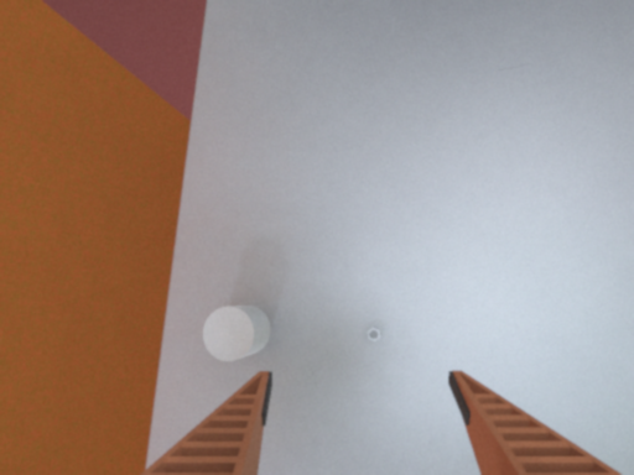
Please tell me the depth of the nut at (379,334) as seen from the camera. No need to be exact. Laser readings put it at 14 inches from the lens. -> According to the information above, 14 inches.
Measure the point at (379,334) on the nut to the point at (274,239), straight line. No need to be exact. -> It comes to 5 inches.
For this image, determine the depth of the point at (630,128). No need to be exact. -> That's 14 inches.
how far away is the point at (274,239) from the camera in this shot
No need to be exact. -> It's 15 inches away.
